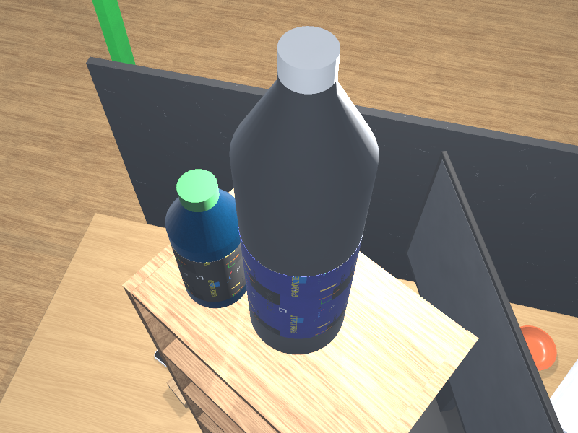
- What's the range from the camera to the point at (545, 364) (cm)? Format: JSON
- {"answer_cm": 118.6}
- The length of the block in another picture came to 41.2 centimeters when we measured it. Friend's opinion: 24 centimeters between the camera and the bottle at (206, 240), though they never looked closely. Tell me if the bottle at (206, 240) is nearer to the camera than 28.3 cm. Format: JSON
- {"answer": false}
